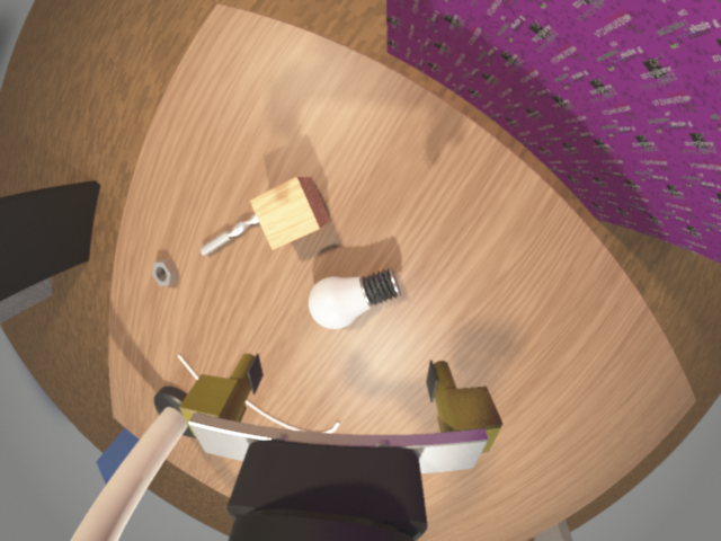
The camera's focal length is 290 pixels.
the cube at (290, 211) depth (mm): 197
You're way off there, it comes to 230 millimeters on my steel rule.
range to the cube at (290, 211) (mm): 230
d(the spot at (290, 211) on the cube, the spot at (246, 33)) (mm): 216
